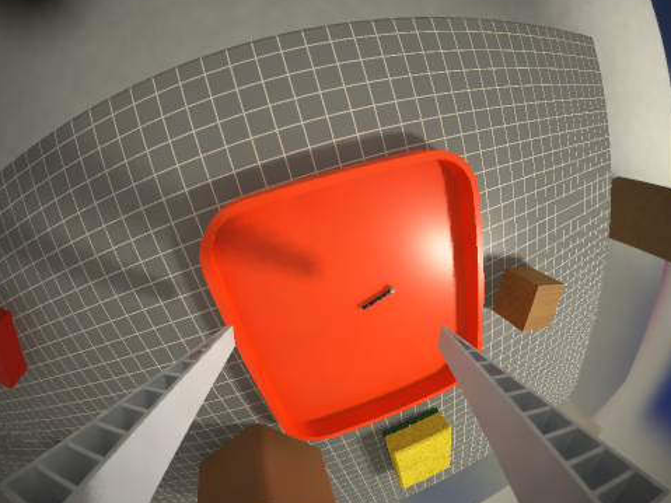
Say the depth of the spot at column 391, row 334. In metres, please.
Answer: 0.208
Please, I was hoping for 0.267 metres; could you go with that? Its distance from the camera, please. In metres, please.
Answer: 0.208
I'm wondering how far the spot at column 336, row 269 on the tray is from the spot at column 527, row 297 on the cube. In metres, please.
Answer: 0.147
